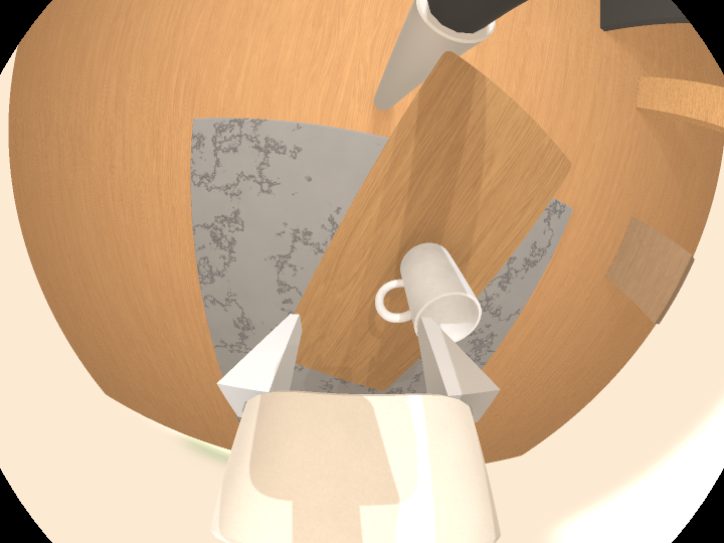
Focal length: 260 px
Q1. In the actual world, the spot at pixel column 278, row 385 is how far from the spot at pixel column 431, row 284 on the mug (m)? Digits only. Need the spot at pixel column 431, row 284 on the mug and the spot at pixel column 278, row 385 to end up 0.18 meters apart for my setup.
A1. 0.183

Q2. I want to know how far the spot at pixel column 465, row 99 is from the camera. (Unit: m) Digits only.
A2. 0.221

